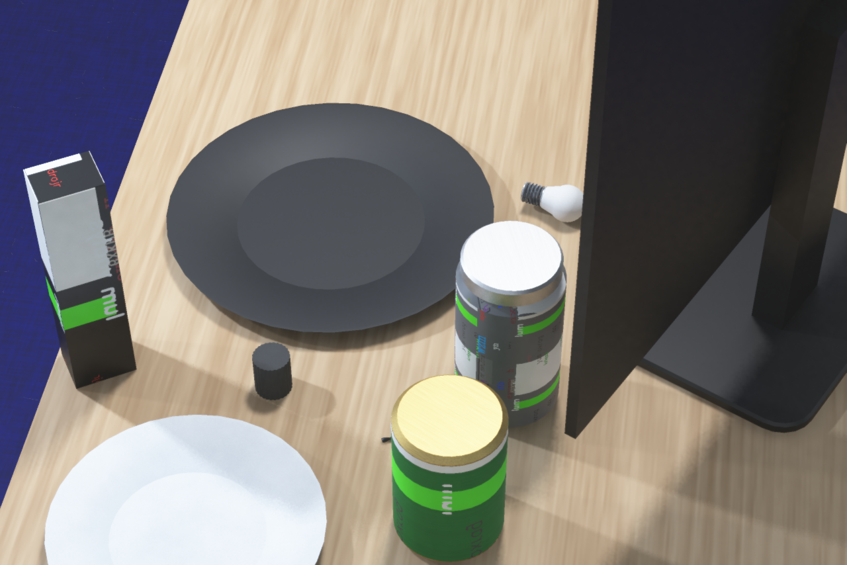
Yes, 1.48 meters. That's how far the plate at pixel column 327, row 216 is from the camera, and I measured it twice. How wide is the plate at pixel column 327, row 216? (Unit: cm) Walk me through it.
Distance from the camera = 148.0 cm (your figure)
Edge pixels: (167, 231), (493, 203)
Size in the image = √((493 − 167)² + (231 − 203)²) = 327 px
Focal length ≈ 1940 px
Actual size = distance from the camera × size in the image / focal length = 148.0 × 327 / 1940 = 24.9 cm
